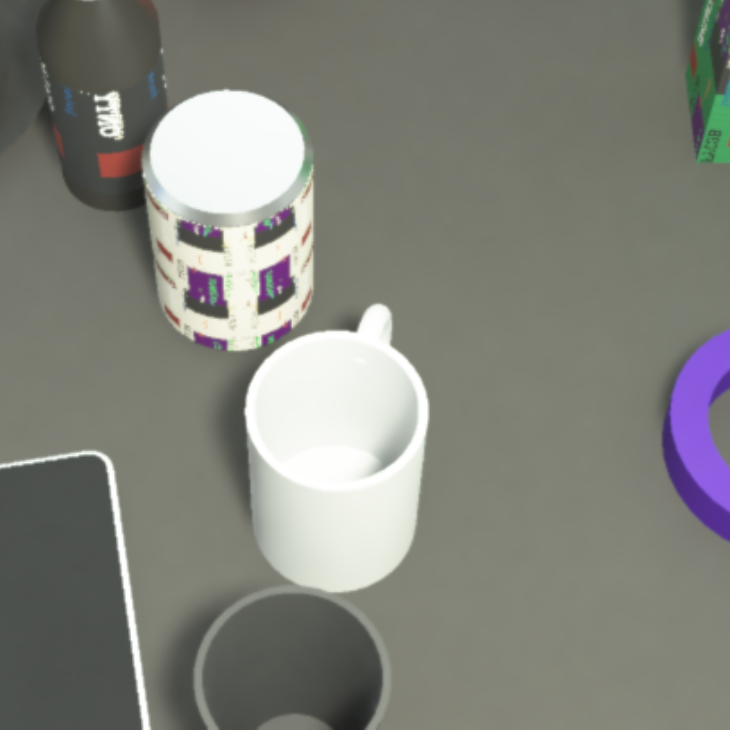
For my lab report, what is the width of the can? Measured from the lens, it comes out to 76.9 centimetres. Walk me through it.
Distance from the camera = 76.9 cm (from the question)
Edge pixels: (149, 220), (312, 220)
Size in pixels = 312 - 149 = 163 px
Focal length ≈ 1870 px
True size = distance from the camera · size in pixels / focal length = 76.9 · 163 / 1870 = 6.7 cm
